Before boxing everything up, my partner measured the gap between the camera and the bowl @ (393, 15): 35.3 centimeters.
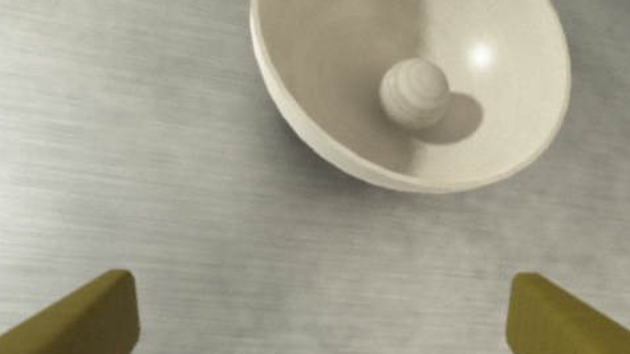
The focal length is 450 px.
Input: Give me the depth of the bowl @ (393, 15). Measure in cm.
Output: 35.3 centimeters.
